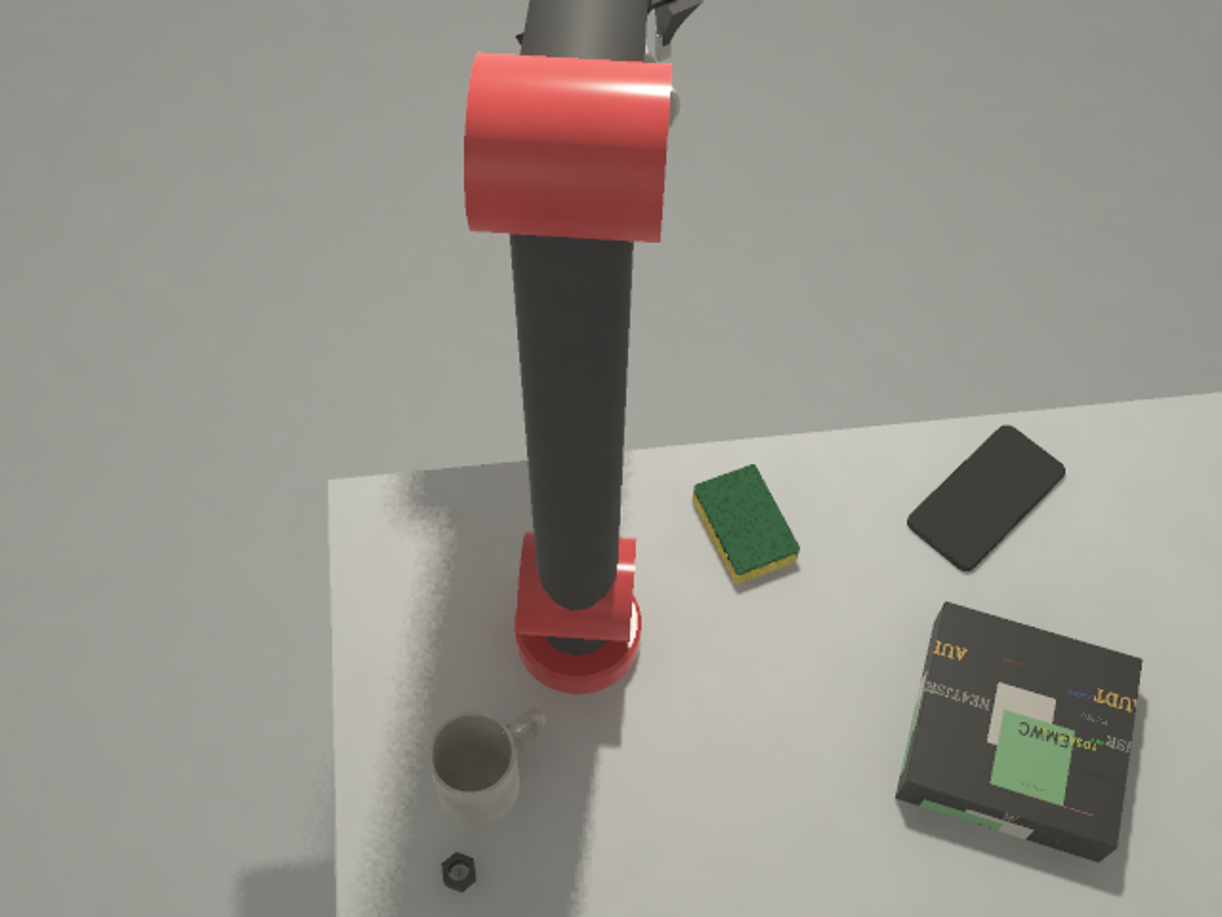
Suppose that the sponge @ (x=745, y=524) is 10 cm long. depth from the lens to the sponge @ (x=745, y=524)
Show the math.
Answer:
Actual span = 10.0 cm, as given
Edge pixels: (722, 475), (769, 571)
Span in pixels = sqrt((769 - 722)**2 + (571 - 475)**2) = 107 px
Focal length ~ 1380 px
Depth = focal length * actual span / span in pixels = 1380 * 10.0 / 107 = 129.0 cm
